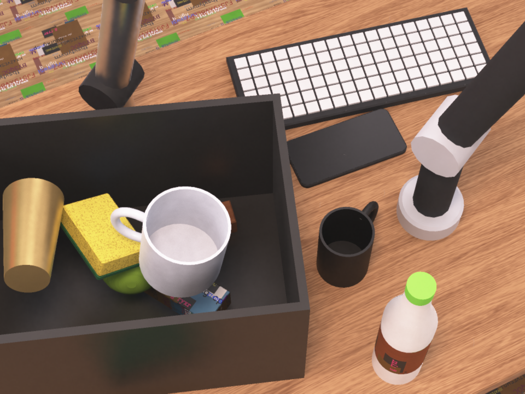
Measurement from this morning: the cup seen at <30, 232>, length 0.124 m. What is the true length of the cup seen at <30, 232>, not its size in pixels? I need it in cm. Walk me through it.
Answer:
Actual size = 12.4 cm (from the question)
Answer: 12.4 cm
